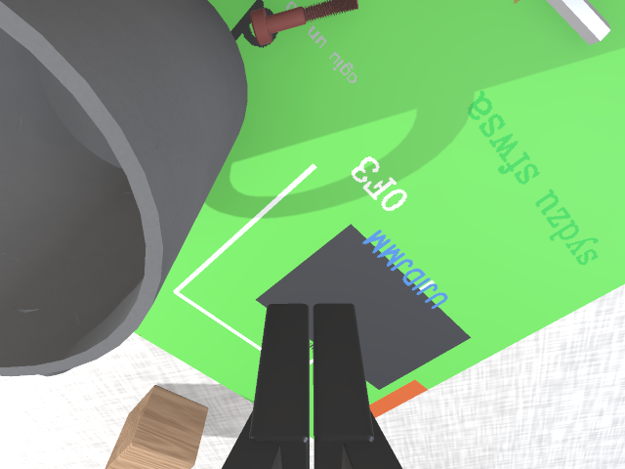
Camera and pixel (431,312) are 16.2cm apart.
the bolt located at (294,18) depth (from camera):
10cm.
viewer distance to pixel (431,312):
16.2cm.
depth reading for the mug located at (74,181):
10.9cm.
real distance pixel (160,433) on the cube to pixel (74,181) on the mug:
12.1cm.
